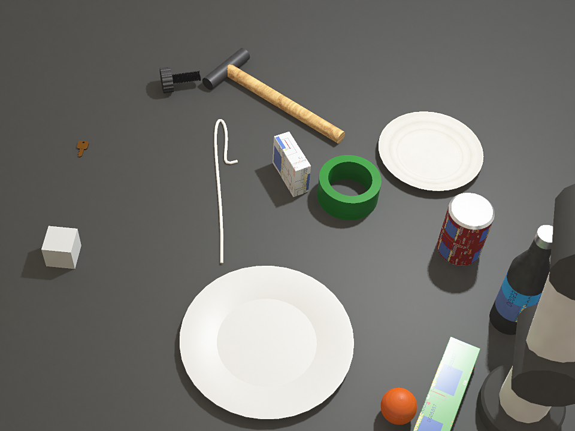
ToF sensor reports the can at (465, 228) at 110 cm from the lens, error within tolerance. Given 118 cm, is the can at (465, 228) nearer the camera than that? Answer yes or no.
Yes
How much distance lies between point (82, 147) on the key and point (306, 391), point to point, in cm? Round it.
About 48 cm
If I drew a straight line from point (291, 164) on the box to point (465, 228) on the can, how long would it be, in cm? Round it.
About 24 cm
